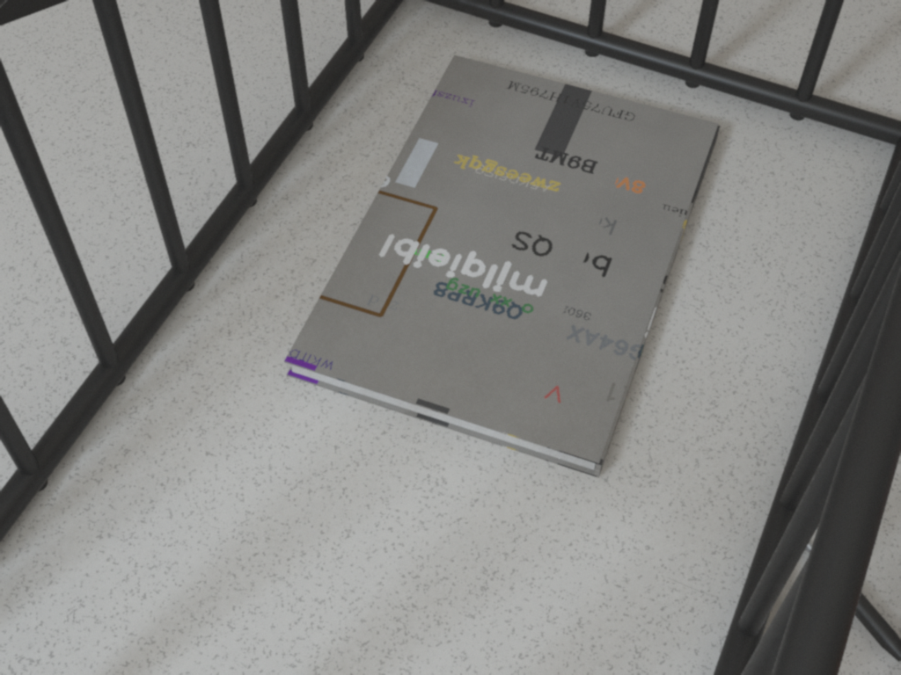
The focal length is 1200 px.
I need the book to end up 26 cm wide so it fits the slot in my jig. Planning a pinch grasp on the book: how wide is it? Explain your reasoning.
Depth ≈ 48.7 cm
Endpoints: (371, 204), (658, 303)
Size in the image = √((658 - 371)² + (303 - 204)²) = 304 px
True size = depth × size in the image / focal length = 48.7 × 304 / 1200 = 12.3 cm
